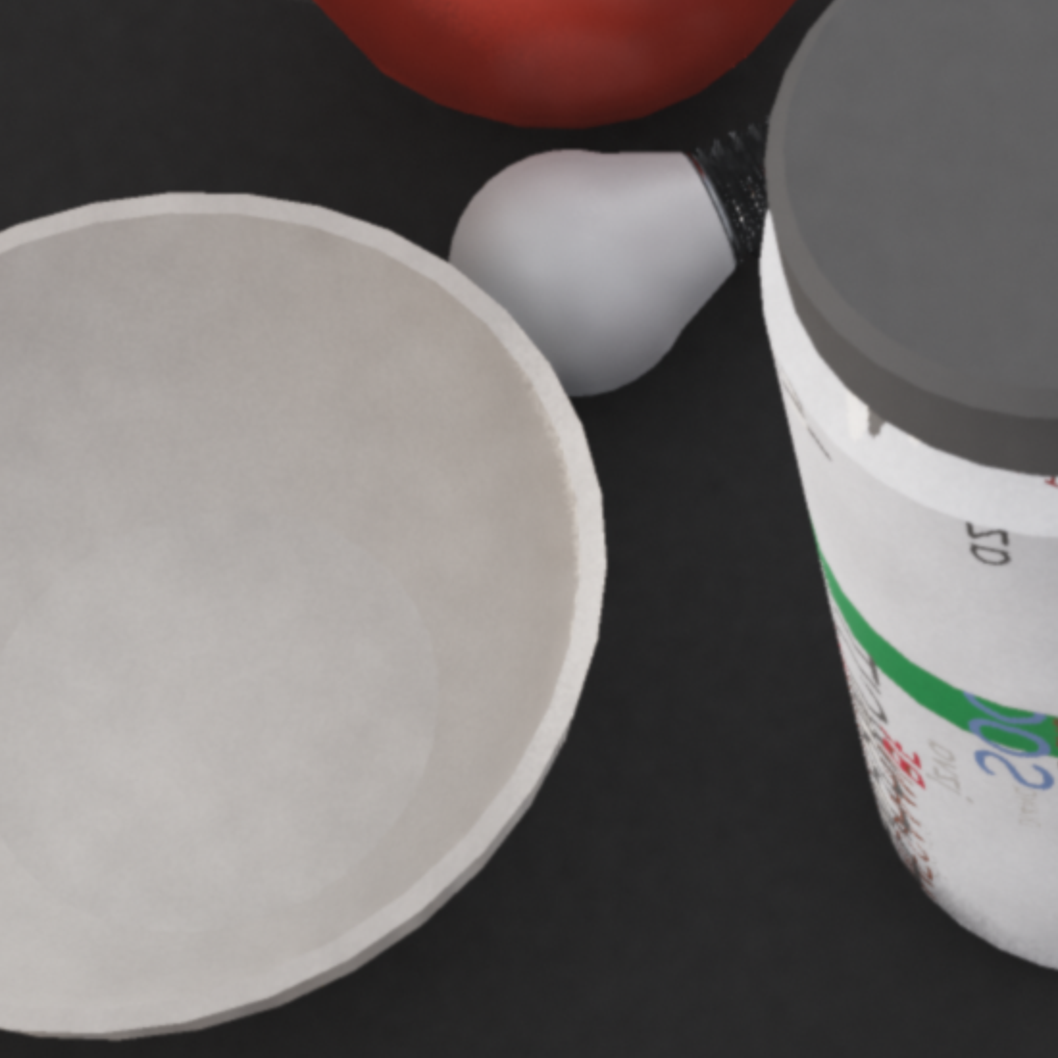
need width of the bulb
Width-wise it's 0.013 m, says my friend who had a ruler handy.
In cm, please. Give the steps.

Real size = 1.3 cm, as given
No estimate is needed, so the answer is 1.3 cm.
